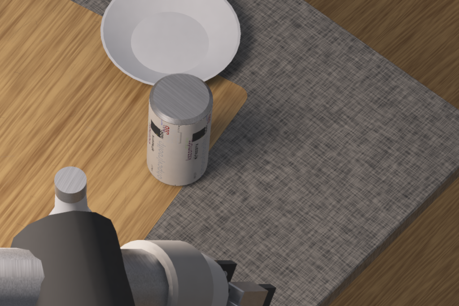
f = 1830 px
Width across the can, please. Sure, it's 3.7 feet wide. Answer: That 3.7 feet doesn't fit this picture. I'd estimate 0.2 feet.
